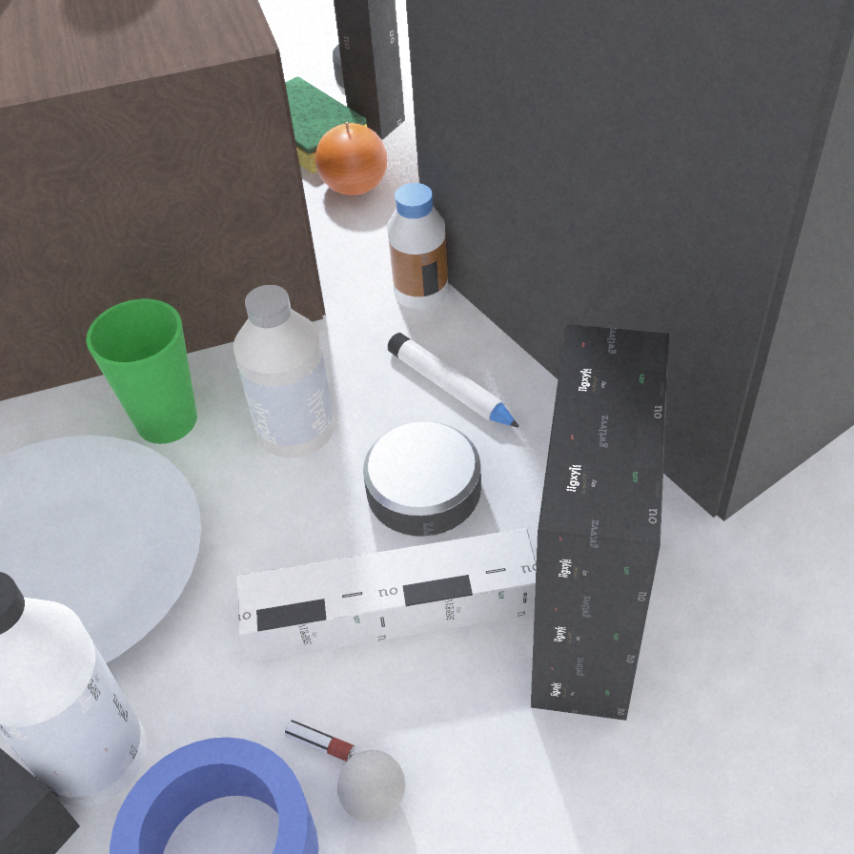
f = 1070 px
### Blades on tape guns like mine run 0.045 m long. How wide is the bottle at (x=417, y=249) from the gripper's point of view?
0.047 m

